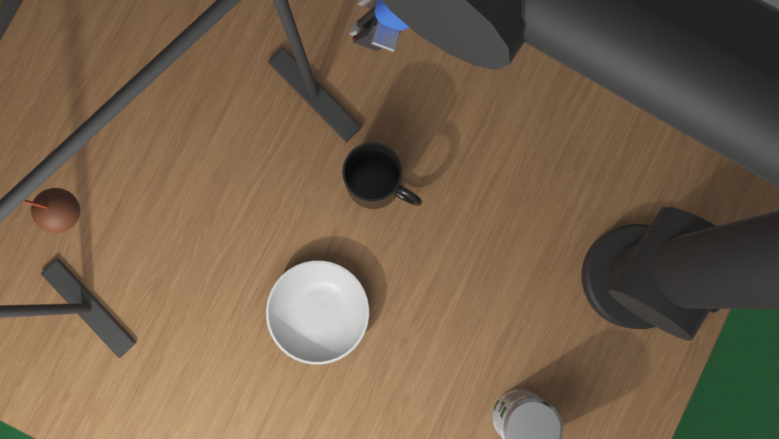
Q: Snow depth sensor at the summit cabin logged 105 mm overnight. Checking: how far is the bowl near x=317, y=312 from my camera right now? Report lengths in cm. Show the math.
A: Actual size: about 13.8 cm
Endpoints: (266, 312), (368, 312)
Size in pixels = 368 - 266 = 102 px
Focal length: about 800 px
Depth = focal length * actual size / size in pixels = 800 * 13.8 / 102 = 108.2 cm
